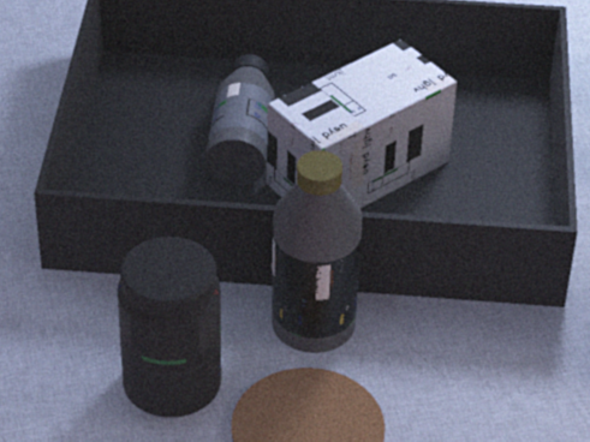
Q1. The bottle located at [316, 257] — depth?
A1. approx. 1221 mm

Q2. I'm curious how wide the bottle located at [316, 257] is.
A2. approx. 59 mm

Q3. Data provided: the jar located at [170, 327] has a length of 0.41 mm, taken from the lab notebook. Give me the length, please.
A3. Roughly 124 mm. The 0.41 mm figure must have the wrong number or unit.

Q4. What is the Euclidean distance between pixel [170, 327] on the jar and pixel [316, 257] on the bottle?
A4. approx. 115 mm

